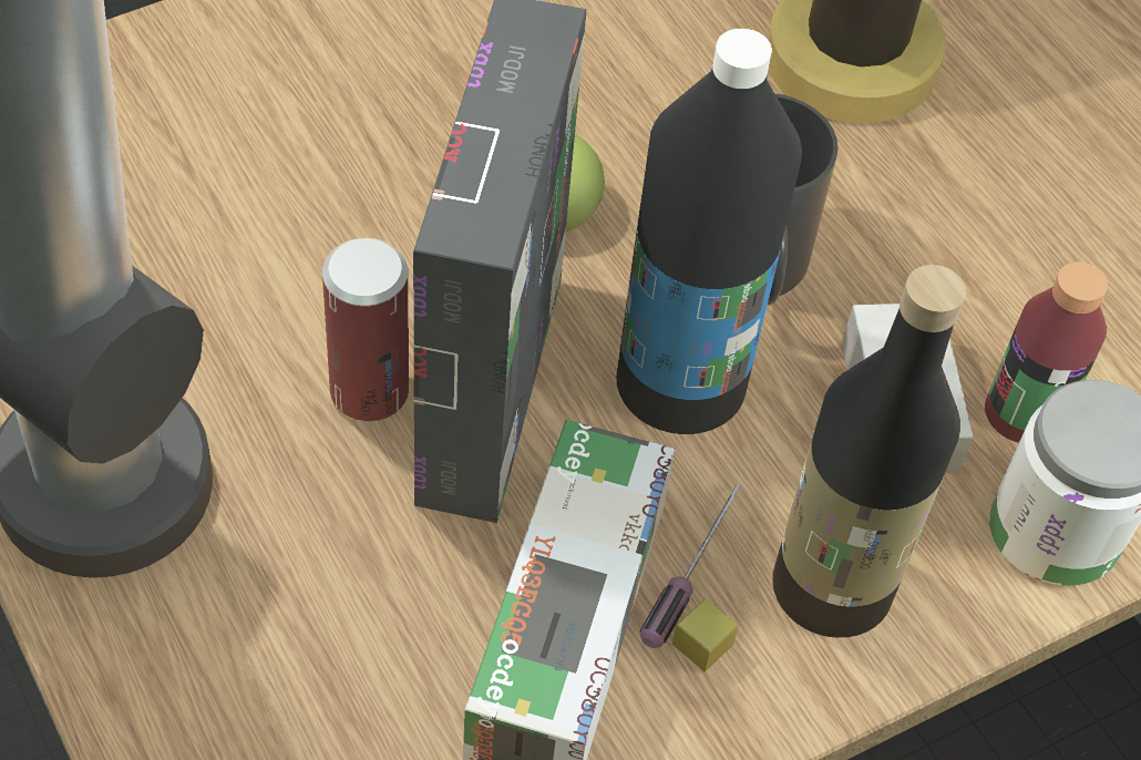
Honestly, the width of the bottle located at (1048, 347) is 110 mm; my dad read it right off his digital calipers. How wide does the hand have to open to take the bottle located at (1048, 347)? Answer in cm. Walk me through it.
Physical span = 11.0 cm (your figure)
No estimate is needed, so the answer is 11.0 cm.
